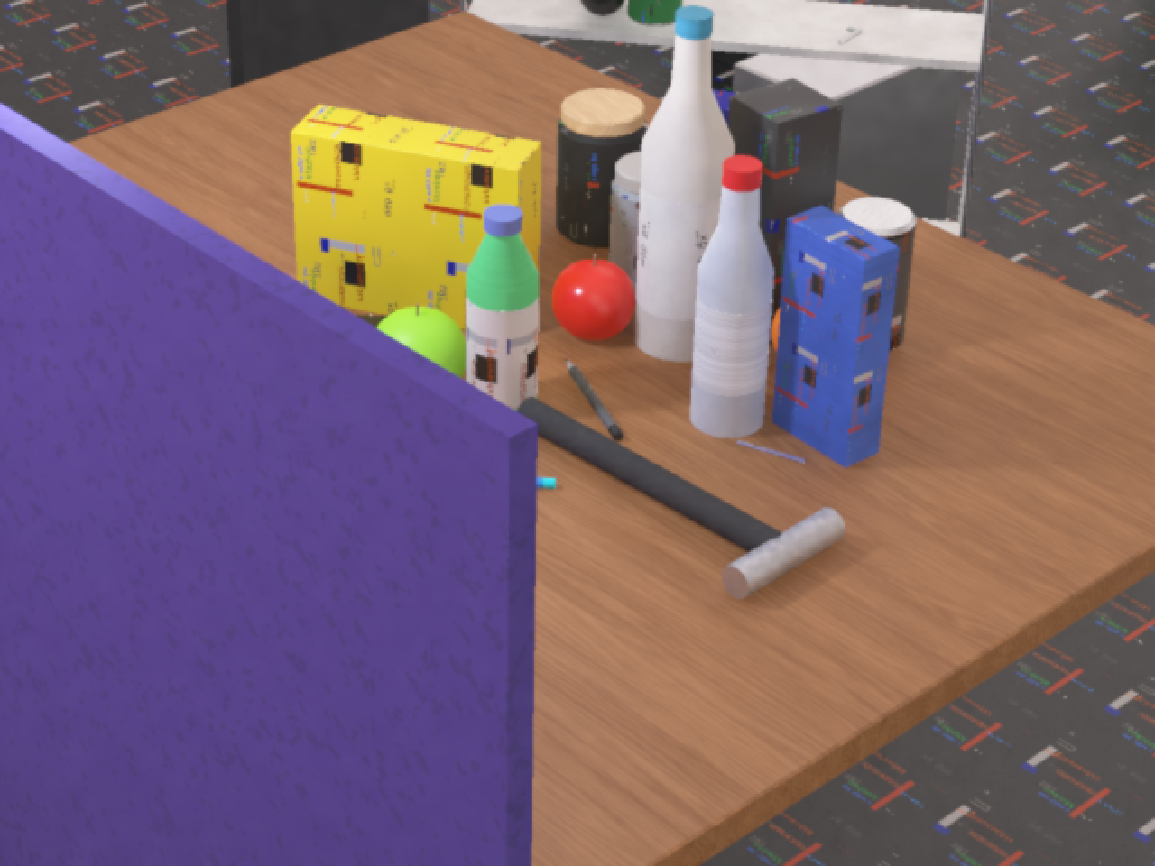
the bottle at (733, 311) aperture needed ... 6 cm.
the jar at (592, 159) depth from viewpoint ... 222 cm.
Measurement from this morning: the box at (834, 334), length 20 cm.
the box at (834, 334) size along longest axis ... 20 cm.
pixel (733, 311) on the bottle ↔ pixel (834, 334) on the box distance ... 8 cm.
